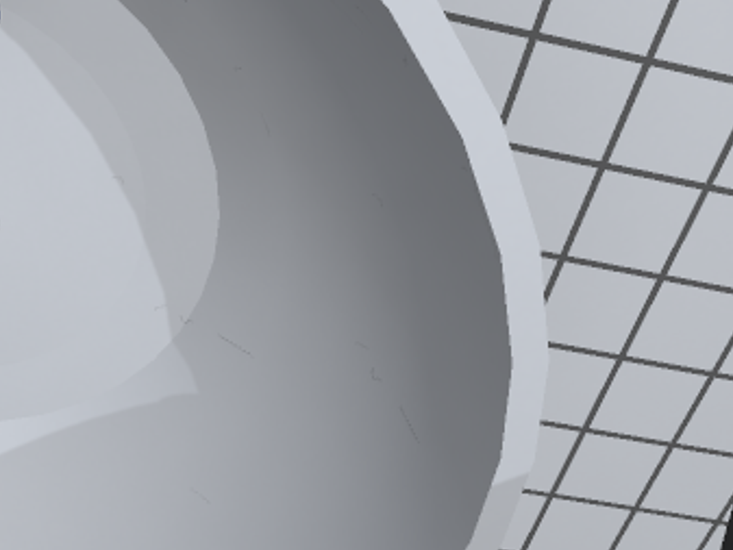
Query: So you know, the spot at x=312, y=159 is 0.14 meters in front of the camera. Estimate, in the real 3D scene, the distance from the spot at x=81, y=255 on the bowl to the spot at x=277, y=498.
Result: Roughly 0.049 meters
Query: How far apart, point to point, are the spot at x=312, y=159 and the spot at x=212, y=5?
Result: Roughly 0.023 meters
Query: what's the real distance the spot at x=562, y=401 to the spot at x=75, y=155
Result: Roughly 0.096 meters
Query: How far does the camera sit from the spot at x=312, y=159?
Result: 0.14 meters
